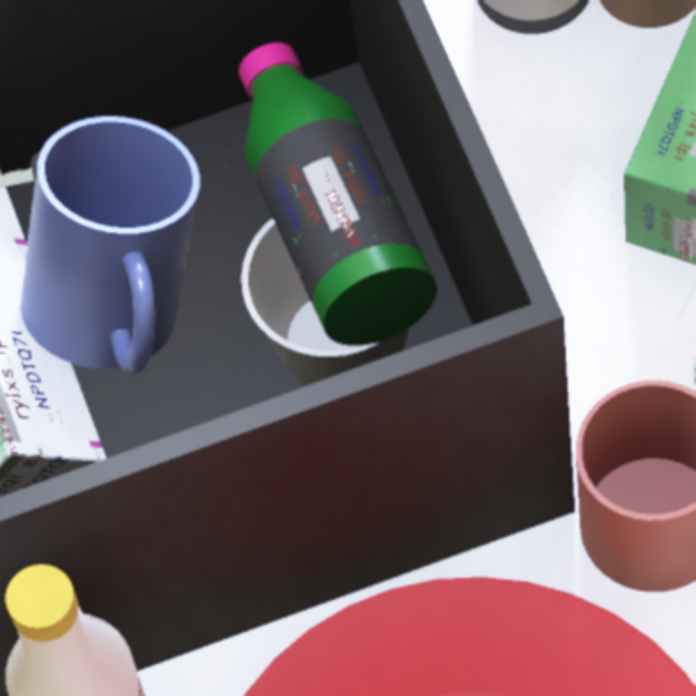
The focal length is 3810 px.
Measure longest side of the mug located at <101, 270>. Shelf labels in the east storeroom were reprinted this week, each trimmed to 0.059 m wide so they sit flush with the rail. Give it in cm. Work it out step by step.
Depth ≈ 184.1 cm
Edge pixels: (88, 367), (127, 119)
Span in the image = √((127 − 88)² + (367 − 119)²) = 251 px
Real span = depth × span in the image ÷ focal length = 184.1 × 251 ÷ 3810 = 12.1 cm
